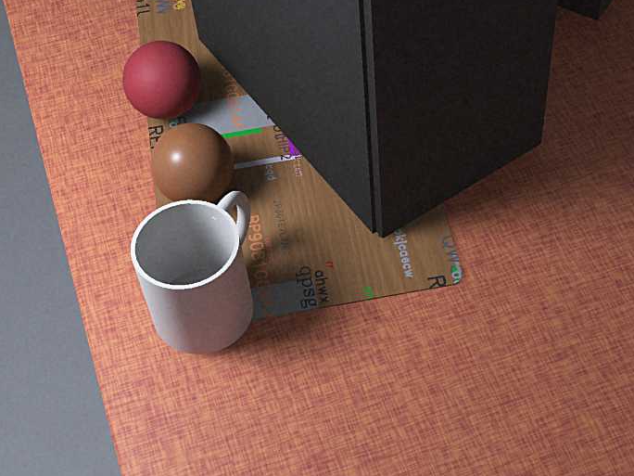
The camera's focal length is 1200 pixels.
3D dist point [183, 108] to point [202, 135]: 8 centimetres
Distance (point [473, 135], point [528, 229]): 8.9 centimetres
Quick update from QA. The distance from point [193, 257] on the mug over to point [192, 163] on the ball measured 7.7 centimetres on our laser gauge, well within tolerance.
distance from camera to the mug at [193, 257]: 98.2 centimetres
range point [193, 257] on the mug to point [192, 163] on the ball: 7.7 centimetres
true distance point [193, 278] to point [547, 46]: 34.3 centimetres
